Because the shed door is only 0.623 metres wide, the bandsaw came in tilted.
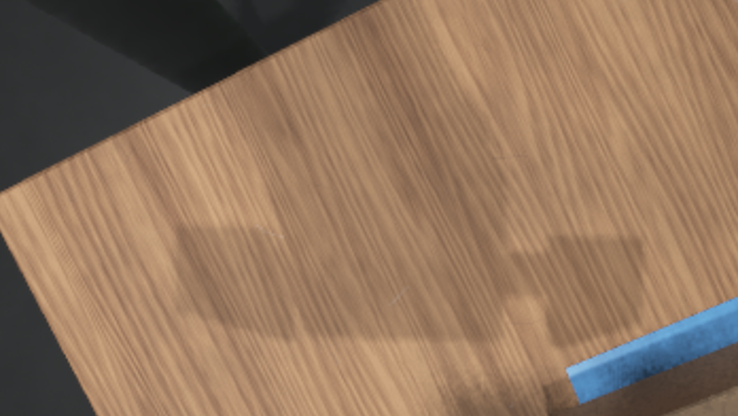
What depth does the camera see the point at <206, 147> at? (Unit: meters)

0.252 metres

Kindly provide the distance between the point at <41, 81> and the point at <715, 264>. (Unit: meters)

0.925 metres

